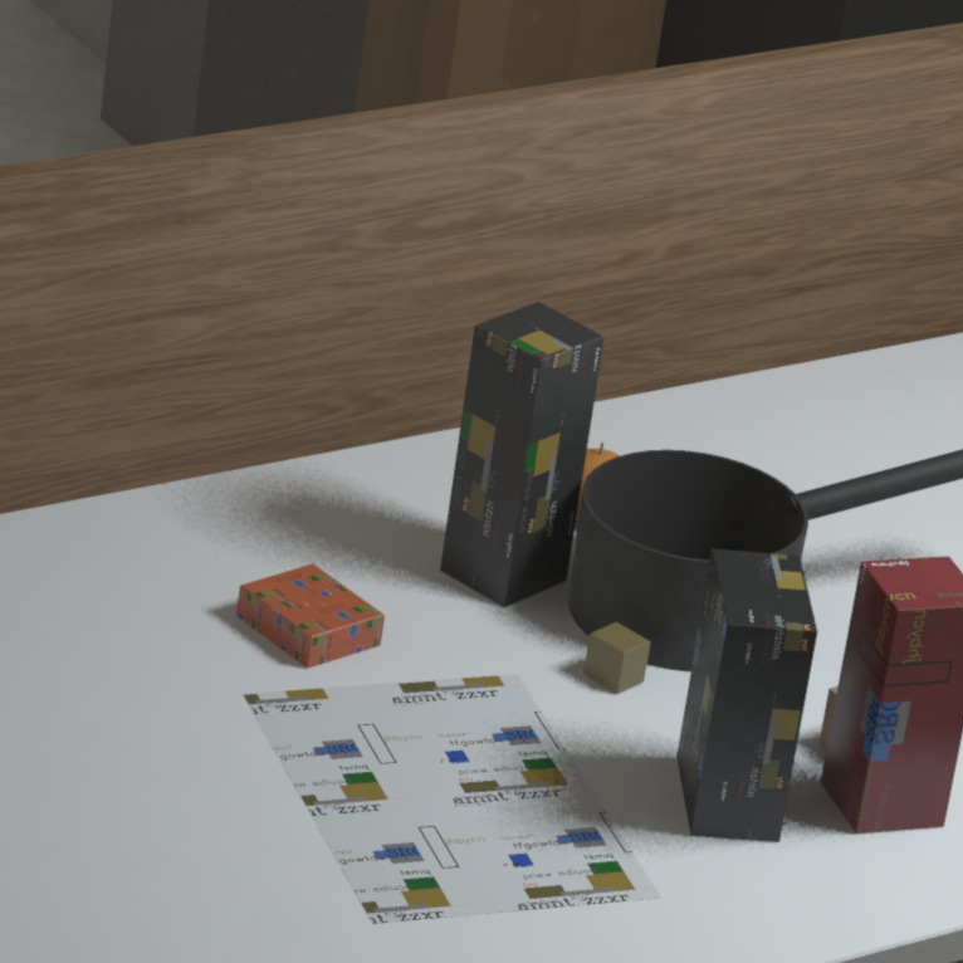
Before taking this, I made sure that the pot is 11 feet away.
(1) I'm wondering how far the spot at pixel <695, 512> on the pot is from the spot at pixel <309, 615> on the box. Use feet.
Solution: 0.9
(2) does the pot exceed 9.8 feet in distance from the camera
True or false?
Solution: True.
